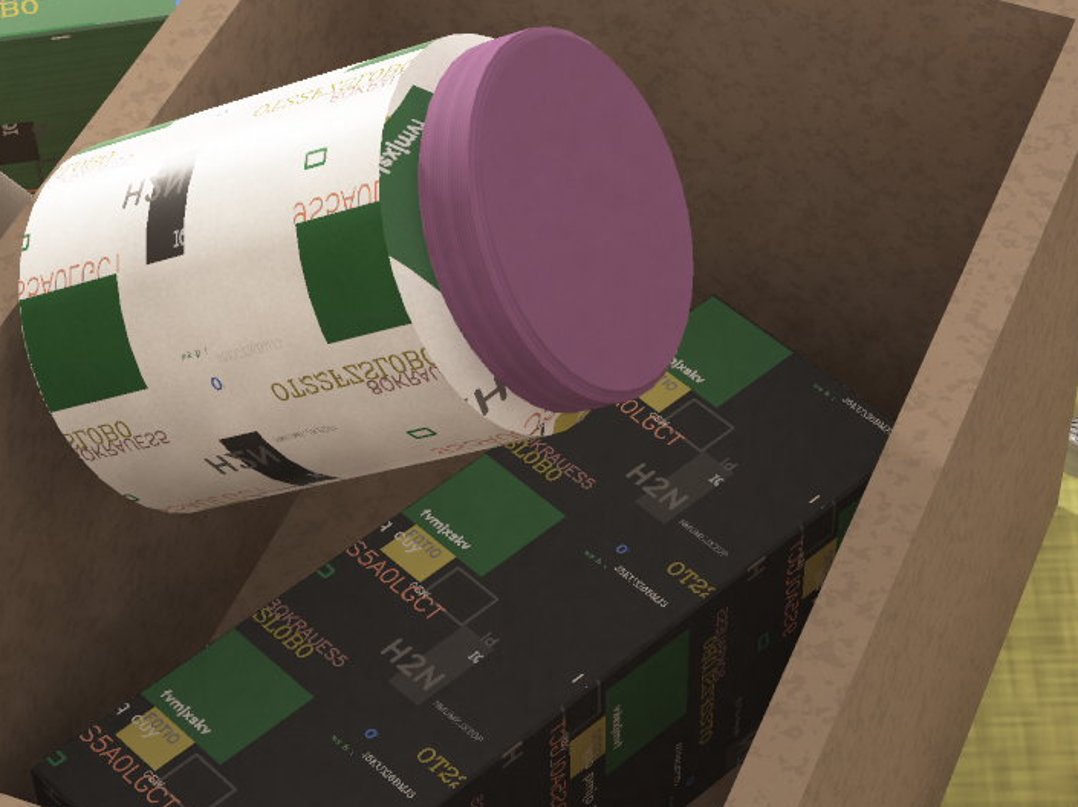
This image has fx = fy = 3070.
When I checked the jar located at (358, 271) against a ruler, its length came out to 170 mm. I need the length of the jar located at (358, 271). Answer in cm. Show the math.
Real size ≈ 17.0 cm (as stated)
There's nothing to calculate: the length is 17.0 cm.
